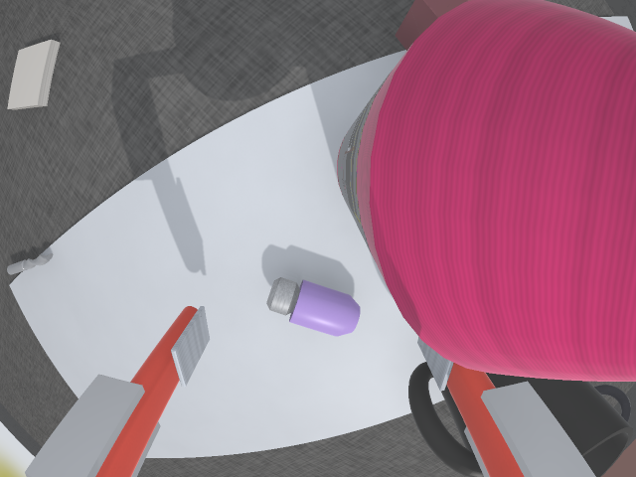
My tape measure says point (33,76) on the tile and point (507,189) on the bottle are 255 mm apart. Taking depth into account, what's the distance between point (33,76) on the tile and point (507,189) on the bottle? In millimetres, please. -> I get 255 mm.
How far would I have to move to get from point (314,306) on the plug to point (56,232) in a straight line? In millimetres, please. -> I get 186 mm.
